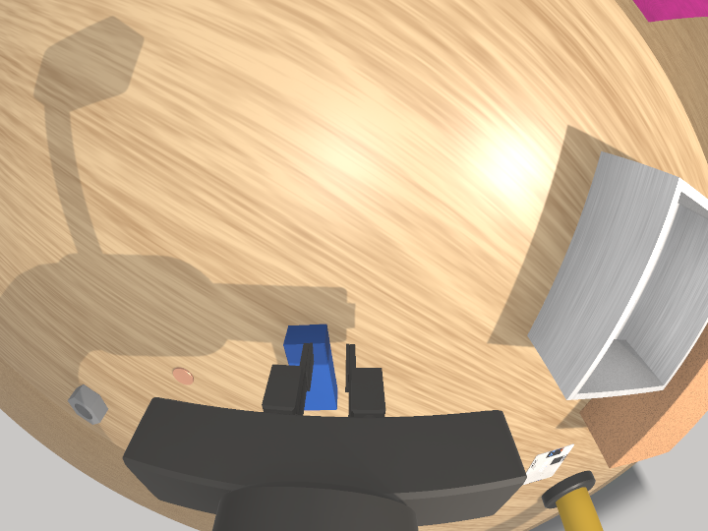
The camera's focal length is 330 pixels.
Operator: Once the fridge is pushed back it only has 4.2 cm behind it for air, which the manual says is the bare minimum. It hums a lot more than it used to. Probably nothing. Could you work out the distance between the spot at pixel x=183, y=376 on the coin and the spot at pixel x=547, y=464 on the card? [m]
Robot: It's about 0.411m.
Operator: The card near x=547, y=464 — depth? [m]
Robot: Somewhere near 0.301m.
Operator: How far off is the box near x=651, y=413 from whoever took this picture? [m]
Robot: 0.17m, roughly.
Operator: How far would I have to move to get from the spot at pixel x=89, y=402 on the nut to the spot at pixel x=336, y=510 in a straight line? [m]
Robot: That's roughly 0.32m.
